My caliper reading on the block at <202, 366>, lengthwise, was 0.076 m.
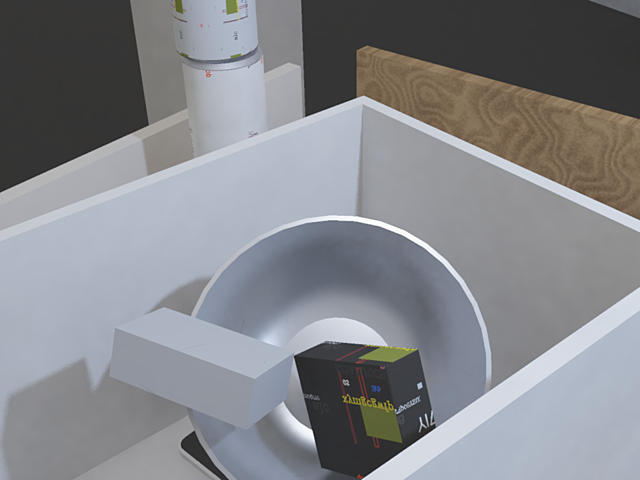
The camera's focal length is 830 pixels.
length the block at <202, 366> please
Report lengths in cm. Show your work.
Physical size = 7.6 cm (given)
There's nothing to calculate: the length is 7.6 cm.
